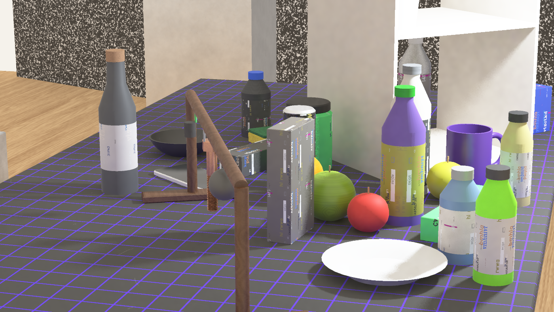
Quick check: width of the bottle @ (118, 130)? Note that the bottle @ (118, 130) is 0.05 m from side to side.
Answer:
0.05 m
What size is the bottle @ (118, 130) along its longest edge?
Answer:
0.2 m
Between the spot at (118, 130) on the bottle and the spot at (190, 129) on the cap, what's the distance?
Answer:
0.14 m
